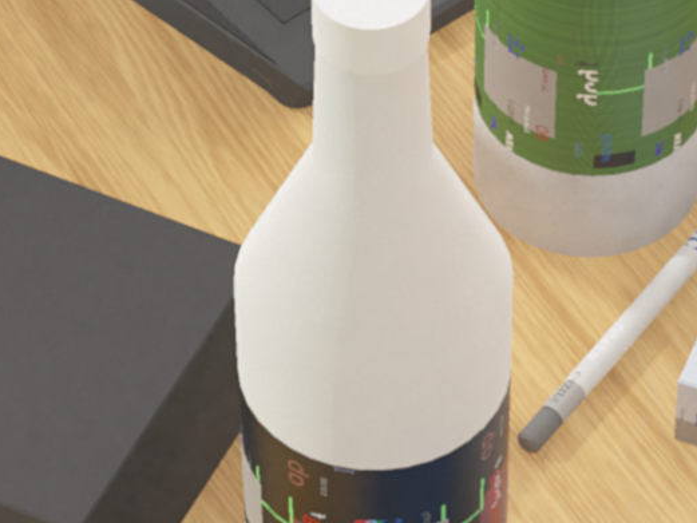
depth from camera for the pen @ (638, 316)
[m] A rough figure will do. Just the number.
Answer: 1.5
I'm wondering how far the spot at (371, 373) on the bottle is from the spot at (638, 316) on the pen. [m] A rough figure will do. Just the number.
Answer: 0.3
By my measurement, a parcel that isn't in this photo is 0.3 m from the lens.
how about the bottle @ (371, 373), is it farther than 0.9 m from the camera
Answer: yes
